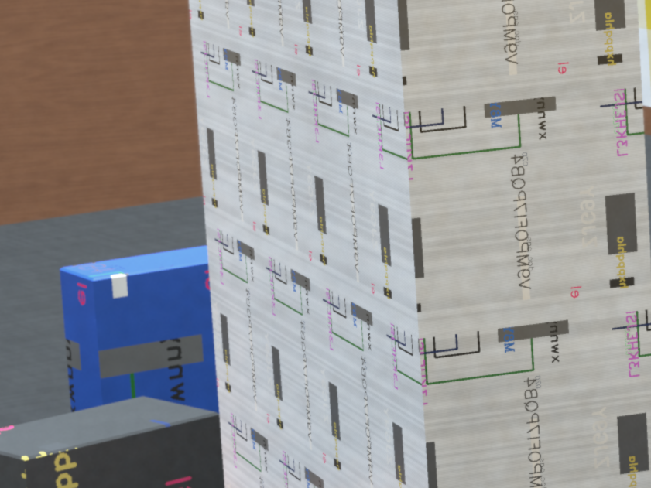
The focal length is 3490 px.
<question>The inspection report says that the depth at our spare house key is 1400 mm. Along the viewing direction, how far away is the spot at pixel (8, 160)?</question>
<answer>approximately 4112 mm</answer>
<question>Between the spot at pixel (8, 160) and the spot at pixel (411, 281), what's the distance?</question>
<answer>approximately 3347 mm</answer>
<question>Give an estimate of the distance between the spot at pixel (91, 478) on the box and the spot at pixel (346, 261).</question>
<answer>approximately 291 mm</answer>
